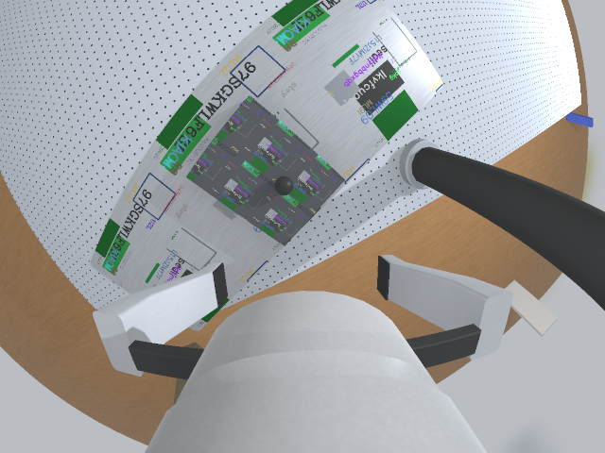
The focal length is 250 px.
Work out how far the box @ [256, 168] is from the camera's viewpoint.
Approx. 12.3 inches
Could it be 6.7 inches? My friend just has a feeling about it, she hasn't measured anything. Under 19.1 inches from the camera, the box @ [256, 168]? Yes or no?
Yes
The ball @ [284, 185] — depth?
Approx. 12 inches
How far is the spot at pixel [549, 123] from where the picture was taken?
Approx. 17.2 inches
